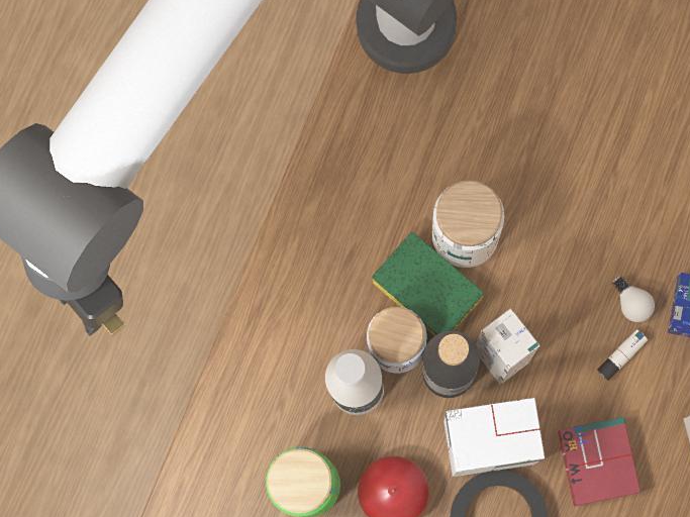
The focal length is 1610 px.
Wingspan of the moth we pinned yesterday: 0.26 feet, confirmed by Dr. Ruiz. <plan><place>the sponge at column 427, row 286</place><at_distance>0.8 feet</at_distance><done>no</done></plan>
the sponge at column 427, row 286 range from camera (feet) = 6
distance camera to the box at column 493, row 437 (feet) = 5.5
